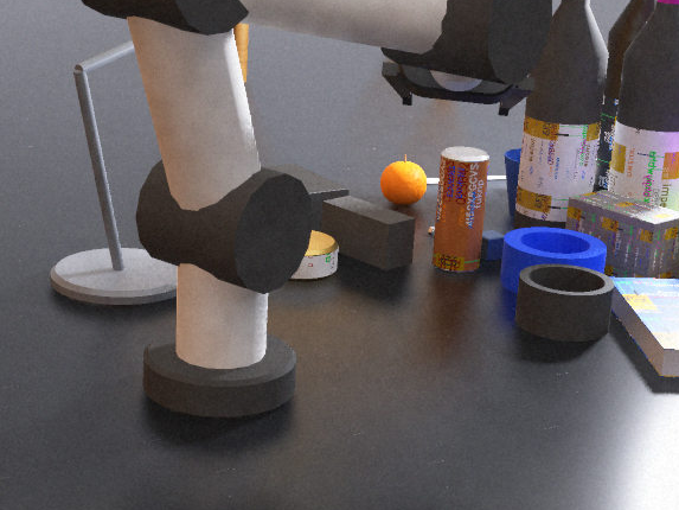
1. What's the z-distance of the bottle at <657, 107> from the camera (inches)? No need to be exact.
About 62 in
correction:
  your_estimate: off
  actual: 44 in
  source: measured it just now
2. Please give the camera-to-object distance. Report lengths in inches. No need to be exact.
44 in
